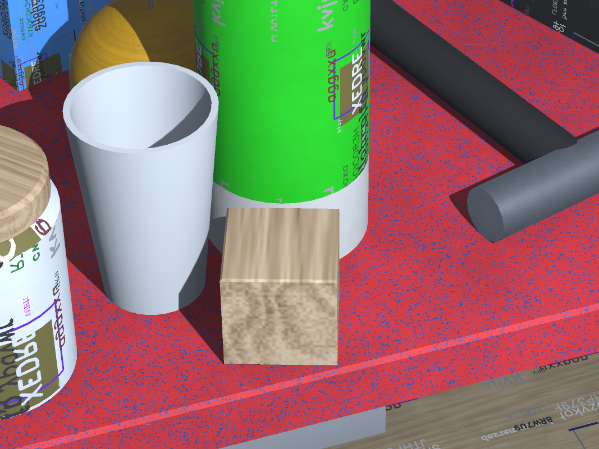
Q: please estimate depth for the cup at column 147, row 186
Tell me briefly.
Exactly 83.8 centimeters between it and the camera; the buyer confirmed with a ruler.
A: Depth: 83.8 centimeters.
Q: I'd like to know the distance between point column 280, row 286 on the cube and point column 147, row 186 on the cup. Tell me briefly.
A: Straight line: 6.9 centimeters.
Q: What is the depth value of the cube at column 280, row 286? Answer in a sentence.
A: It's 83.8 centimeters away.
